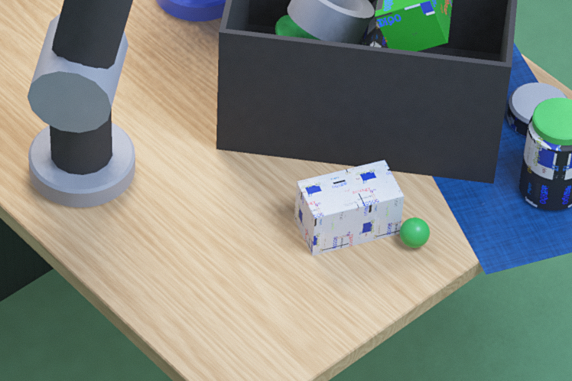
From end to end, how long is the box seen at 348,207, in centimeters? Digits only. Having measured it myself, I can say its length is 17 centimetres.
17
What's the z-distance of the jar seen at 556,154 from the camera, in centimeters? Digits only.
335
